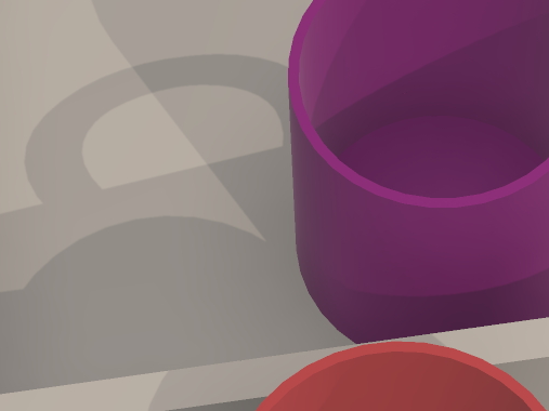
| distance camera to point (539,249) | 118.5 cm |
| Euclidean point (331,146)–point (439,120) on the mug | 3.6 cm |
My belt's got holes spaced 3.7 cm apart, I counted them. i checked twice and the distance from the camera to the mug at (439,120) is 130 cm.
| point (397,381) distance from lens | 115.6 cm |
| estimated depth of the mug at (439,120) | 130 cm |
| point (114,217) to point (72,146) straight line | 2.8 cm |
